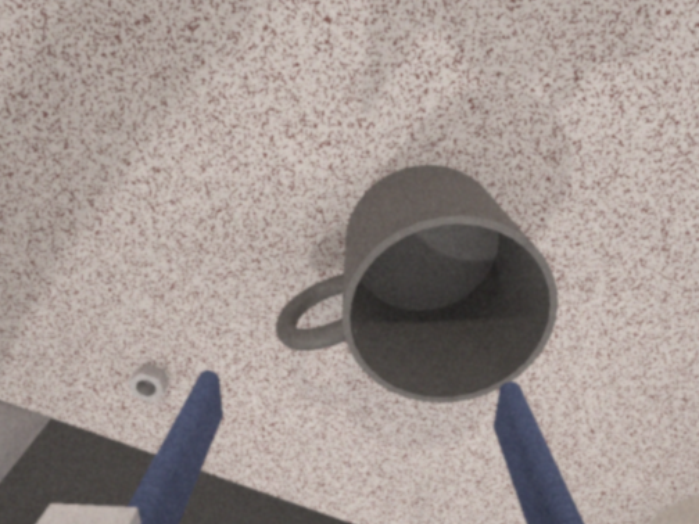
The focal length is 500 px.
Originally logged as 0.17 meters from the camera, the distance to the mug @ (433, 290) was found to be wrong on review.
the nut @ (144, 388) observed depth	0.305 meters
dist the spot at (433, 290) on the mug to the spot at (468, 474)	0.149 meters
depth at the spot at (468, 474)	0.338 meters
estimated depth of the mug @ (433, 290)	0.277 meters
